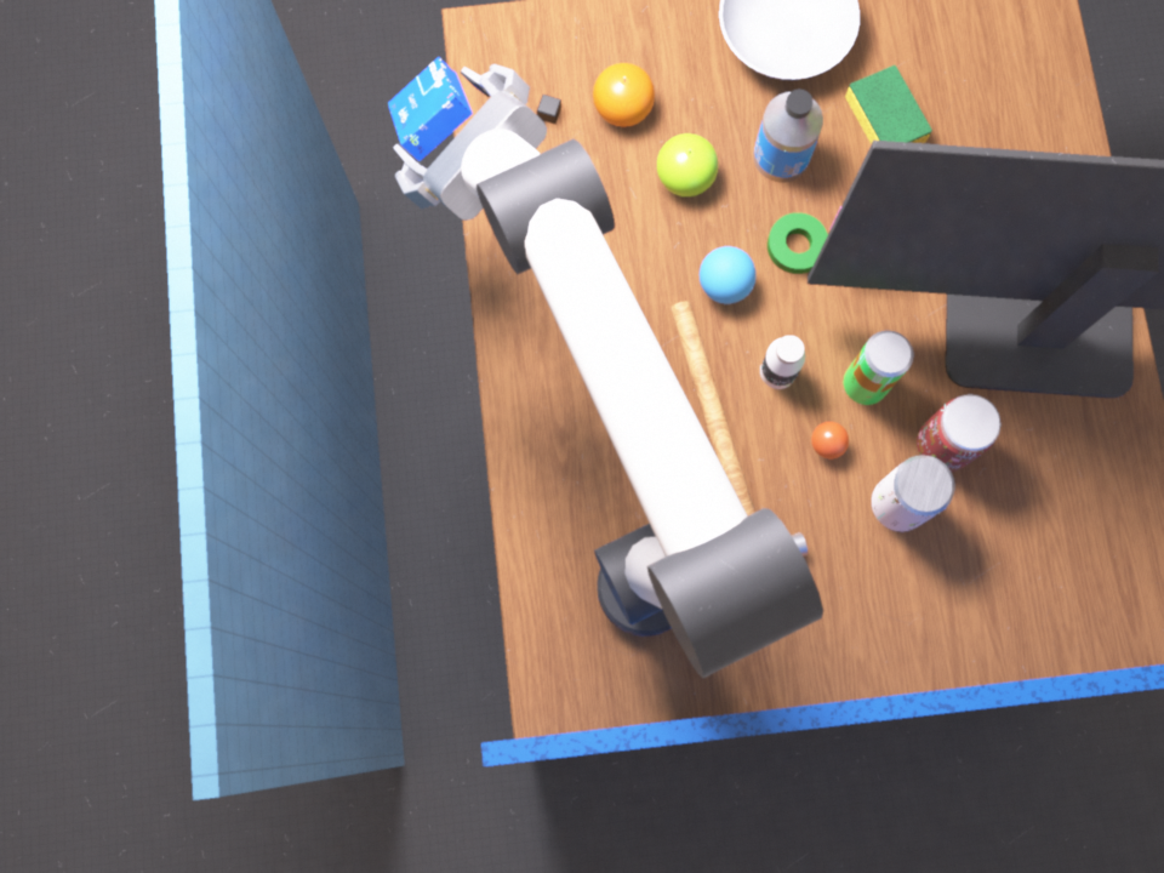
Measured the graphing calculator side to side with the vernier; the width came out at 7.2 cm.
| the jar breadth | 6 cm. |
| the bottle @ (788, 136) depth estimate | 153 cm. |
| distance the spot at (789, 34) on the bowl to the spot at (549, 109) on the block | 32 cm. |
